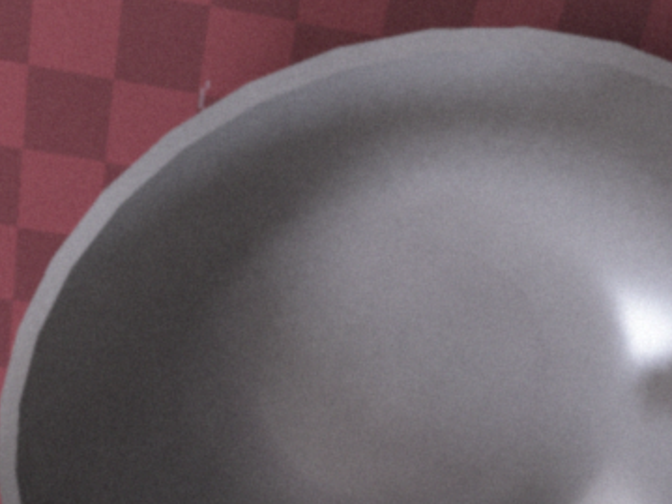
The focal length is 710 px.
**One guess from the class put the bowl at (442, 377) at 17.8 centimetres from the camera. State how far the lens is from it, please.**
15.6 centimetres.

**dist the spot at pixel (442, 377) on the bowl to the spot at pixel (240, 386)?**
4.4 centimetres.

